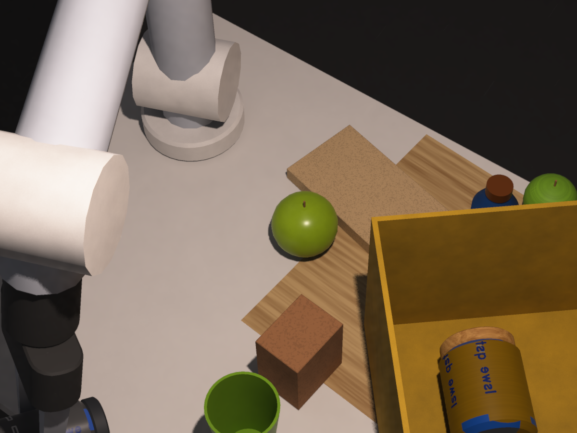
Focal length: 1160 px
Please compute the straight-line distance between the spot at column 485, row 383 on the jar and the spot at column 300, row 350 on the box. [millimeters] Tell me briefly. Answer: 195 mm or so.
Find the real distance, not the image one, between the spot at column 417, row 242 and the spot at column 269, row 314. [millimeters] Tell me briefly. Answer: It comes to 237 mm.
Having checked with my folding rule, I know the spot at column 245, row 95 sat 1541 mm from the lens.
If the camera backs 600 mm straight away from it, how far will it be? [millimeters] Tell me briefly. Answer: That would be 2141 mm.
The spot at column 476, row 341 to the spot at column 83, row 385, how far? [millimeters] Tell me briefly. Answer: I get 440 mm.
